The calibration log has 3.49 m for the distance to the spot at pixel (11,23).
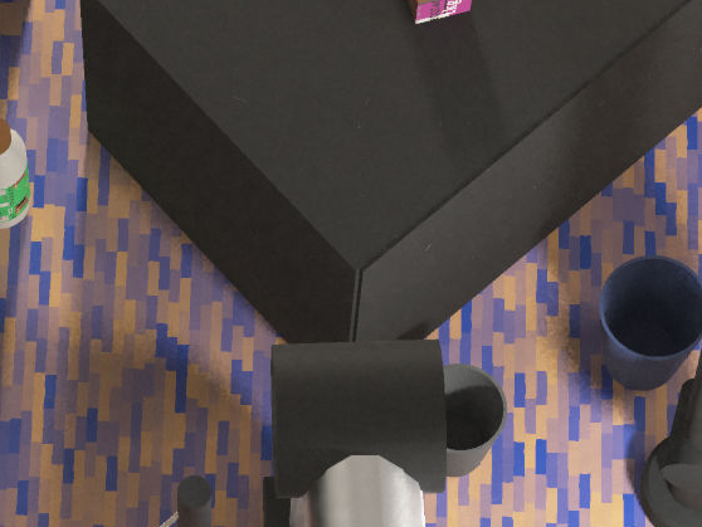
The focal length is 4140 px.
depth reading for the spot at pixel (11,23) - 3.49 m
